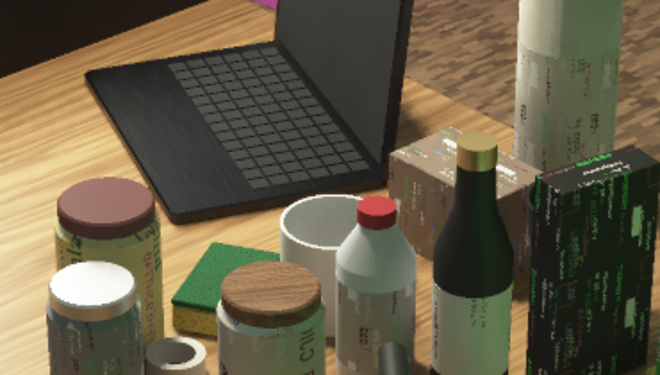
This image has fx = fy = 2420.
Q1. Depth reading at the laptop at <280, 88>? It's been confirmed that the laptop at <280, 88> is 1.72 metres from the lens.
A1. 1.72 metres

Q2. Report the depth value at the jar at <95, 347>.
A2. ~1.34 metres

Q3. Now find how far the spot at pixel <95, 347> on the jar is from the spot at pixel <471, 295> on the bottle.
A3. ~0.21 metres

